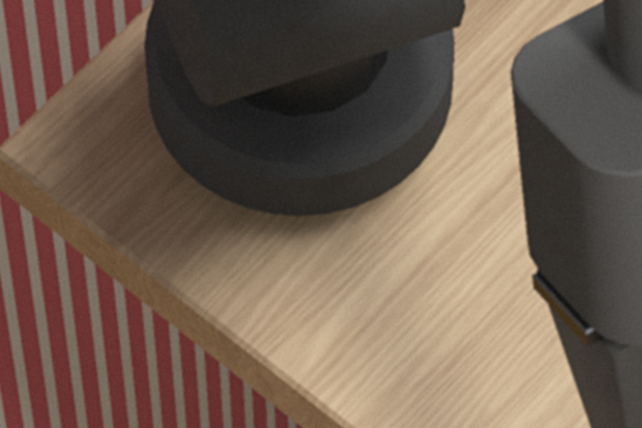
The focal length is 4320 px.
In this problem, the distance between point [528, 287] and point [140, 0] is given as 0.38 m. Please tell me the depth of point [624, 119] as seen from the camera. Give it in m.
About 1.01 m
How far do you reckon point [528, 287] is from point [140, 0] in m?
0.38 m
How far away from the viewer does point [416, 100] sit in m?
About 1.53 m
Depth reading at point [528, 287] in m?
About 1.53 m
